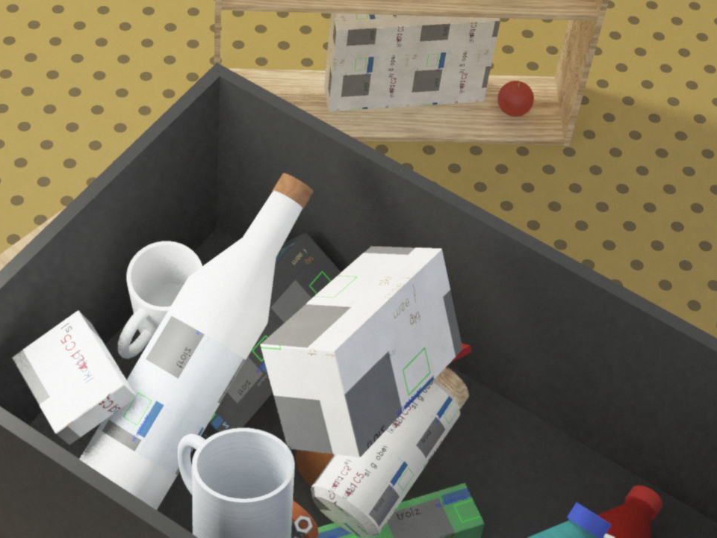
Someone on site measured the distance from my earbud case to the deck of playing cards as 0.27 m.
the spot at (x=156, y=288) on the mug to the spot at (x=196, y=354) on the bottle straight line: 0.17 m
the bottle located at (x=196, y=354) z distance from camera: 1.34 m
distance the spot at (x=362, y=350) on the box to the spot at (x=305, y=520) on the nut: 0.18 m
